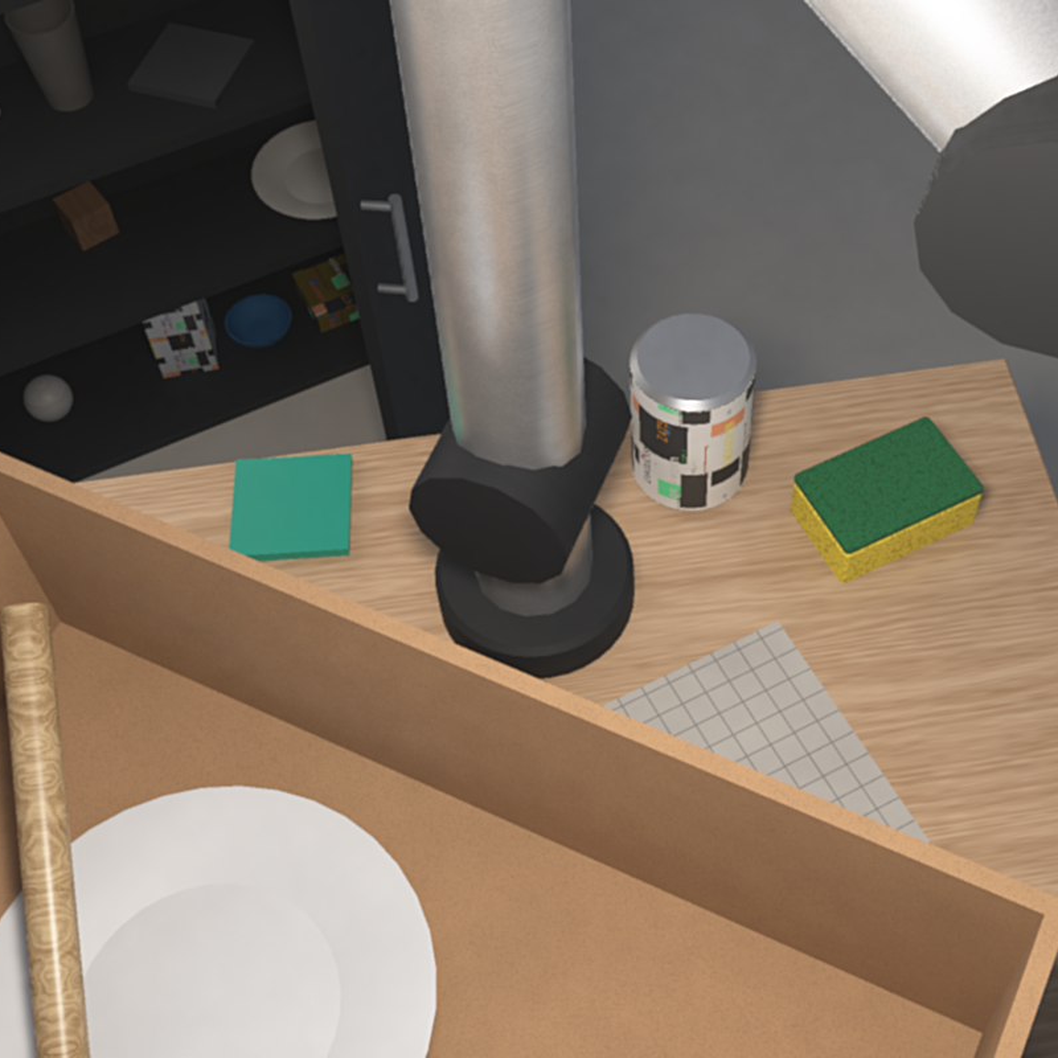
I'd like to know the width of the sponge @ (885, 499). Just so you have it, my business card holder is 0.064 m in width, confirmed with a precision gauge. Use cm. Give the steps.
Distance ~ 102.3 cm
Opposite edges: (861, 444), (912, 552)
Size in the image = sqrt((912 - 861)**2 + (552 - 444)**2) = 119 px
Focal length ~ 1680 px
Real size = distance * size in the image / focal length = 102.3 * 119 / 1680 = 7.2 cm
